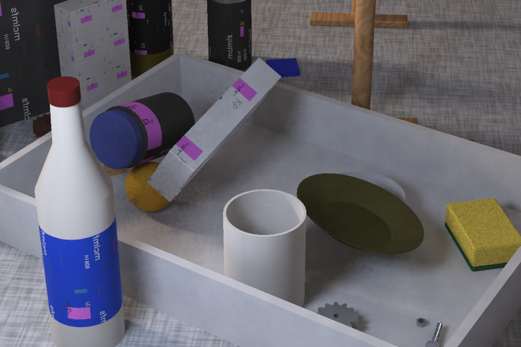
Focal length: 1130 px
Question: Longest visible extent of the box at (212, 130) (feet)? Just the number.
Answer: 0.7

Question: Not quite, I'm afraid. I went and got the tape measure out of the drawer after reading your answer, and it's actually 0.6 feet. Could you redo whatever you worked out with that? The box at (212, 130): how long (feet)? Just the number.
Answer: 0.6

